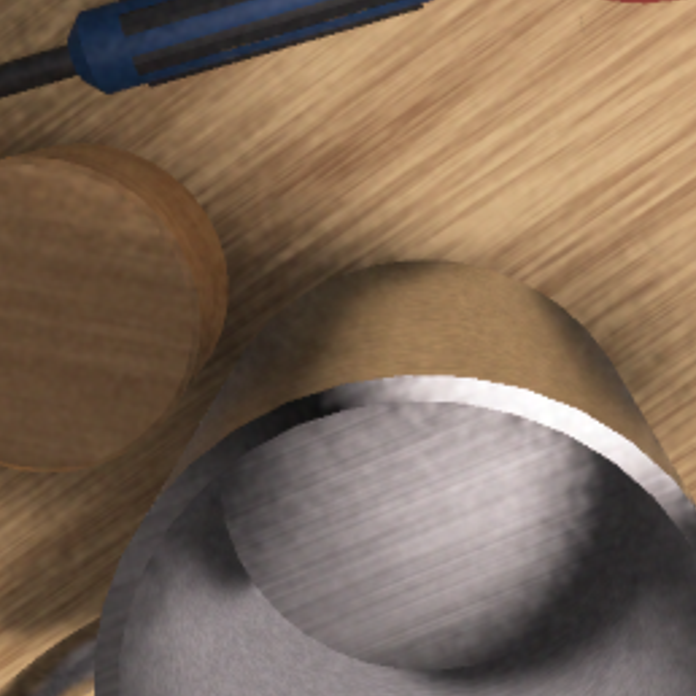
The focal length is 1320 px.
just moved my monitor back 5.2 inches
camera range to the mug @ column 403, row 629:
10 inches
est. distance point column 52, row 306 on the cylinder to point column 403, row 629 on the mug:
3 inches
